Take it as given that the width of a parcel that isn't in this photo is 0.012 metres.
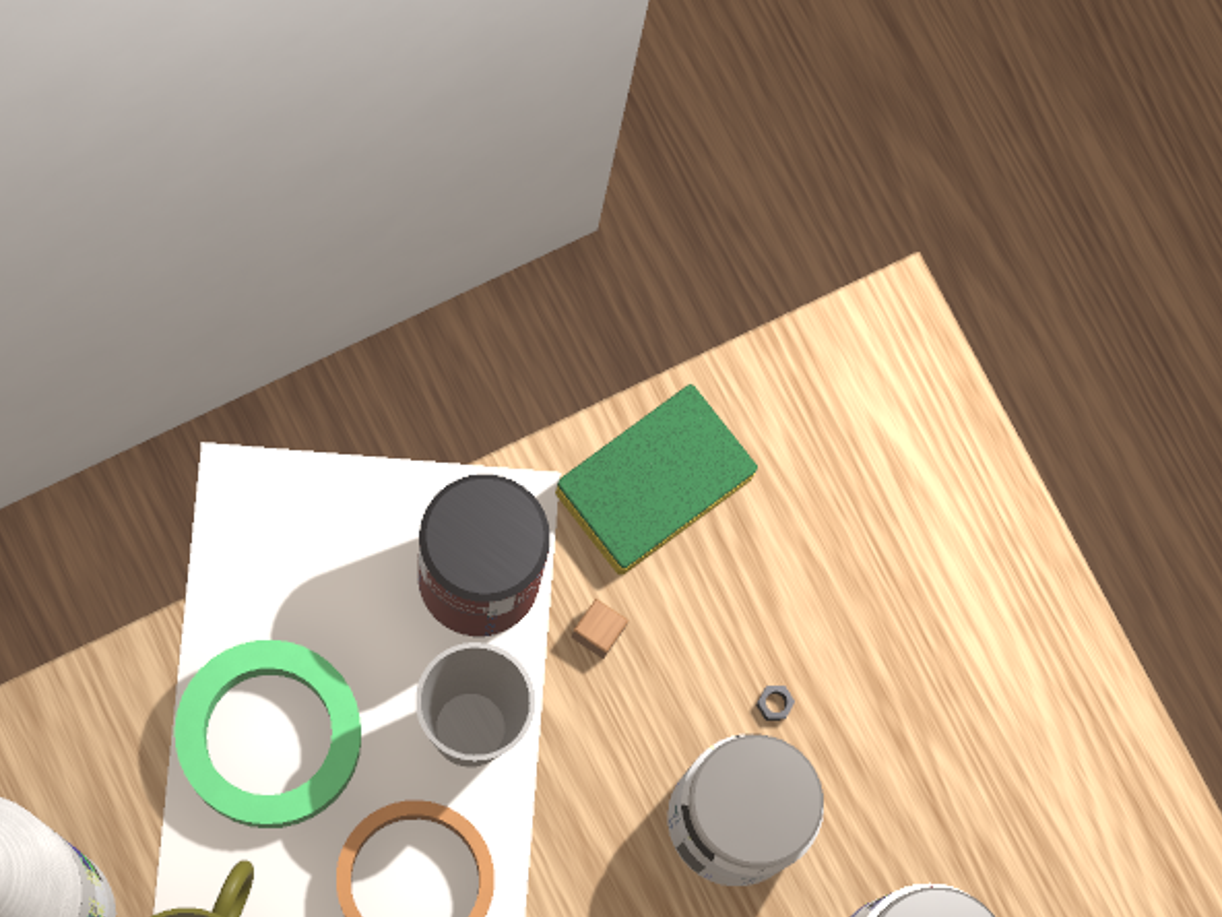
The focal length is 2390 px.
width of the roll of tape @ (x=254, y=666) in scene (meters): 0.11
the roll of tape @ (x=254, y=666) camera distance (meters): 1.42
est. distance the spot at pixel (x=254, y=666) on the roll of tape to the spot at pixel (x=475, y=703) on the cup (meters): 0.13
